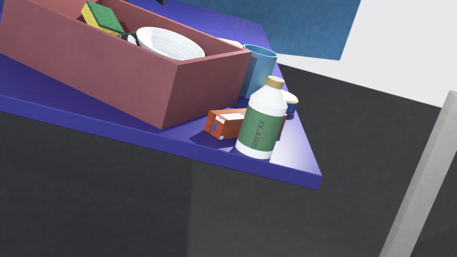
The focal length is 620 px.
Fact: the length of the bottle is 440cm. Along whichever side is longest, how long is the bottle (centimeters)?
I think there's been a mix-up: it looks like 14.5cm, not 440cm.

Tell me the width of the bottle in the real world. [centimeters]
6.6cm

